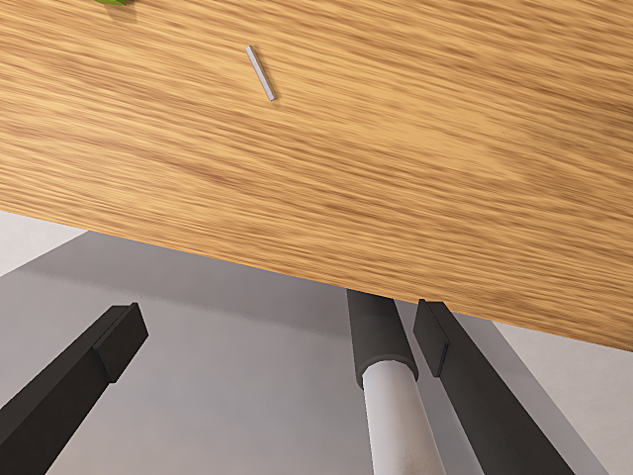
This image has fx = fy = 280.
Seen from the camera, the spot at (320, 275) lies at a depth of 35.2 centimeters.
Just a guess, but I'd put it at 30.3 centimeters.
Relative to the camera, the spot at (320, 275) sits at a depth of 35.2 centimeters.
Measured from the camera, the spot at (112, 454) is 38.9 centimeters away.
